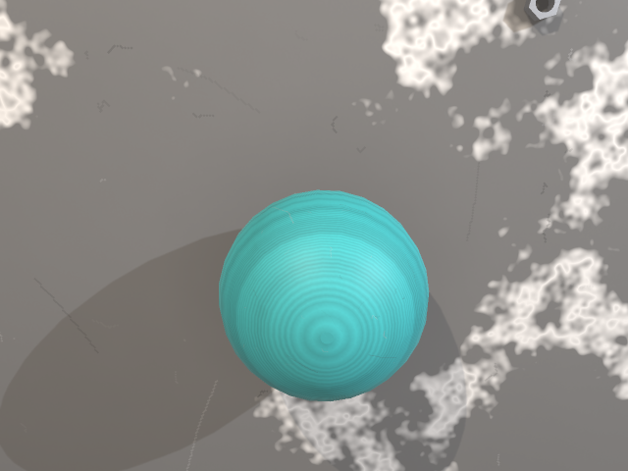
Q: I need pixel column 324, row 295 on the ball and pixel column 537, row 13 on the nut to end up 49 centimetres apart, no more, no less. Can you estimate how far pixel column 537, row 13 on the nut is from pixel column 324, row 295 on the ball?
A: 12.1 centimetres
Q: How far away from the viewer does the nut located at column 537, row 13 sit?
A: 19.4 centimetres
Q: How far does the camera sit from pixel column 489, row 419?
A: 23.8 centimetres
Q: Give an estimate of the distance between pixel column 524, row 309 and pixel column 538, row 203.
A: 4.2 centimetres
